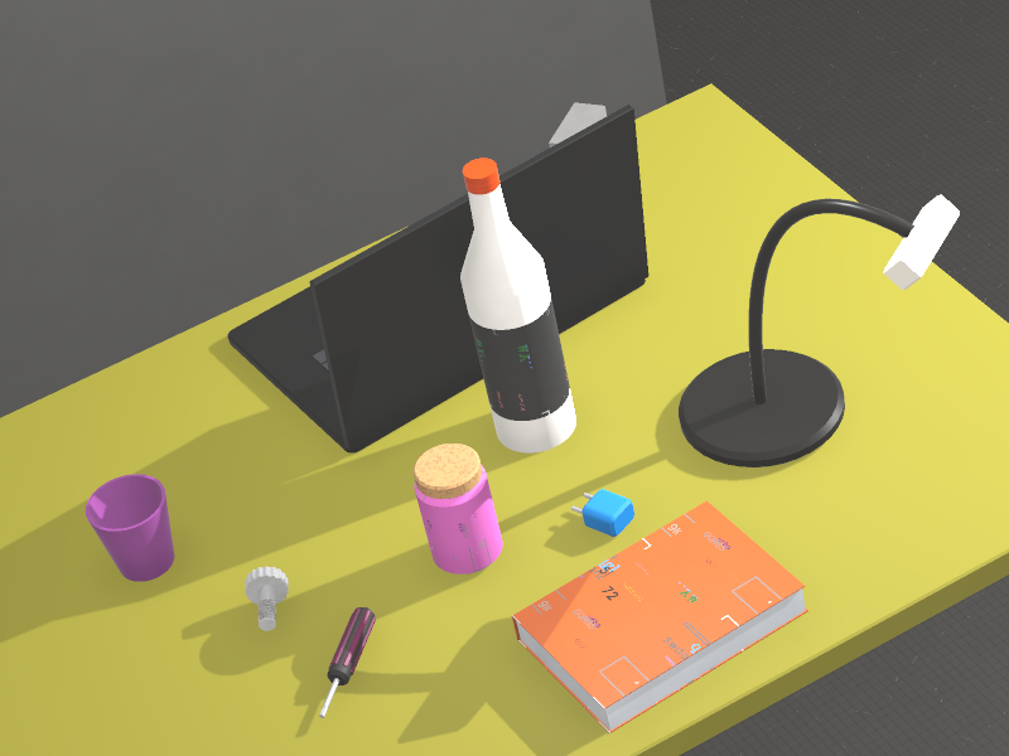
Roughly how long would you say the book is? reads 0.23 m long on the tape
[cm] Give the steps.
Real span = 23.0 cm (as stated)
There's nothing to calculate: the length is 23.0 cm.
